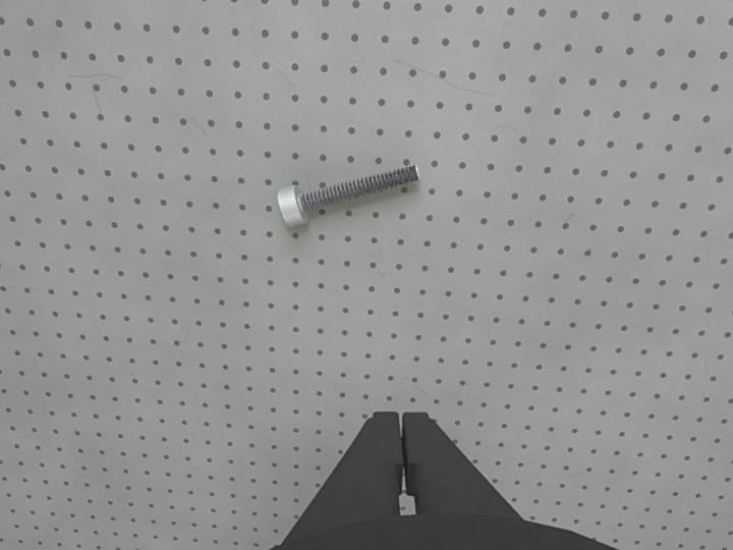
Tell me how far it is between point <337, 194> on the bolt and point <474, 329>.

8.6 centimetres

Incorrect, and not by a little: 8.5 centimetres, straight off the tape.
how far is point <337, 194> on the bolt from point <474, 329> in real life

8.5 centimetres

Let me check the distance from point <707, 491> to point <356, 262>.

20.3 centimetres

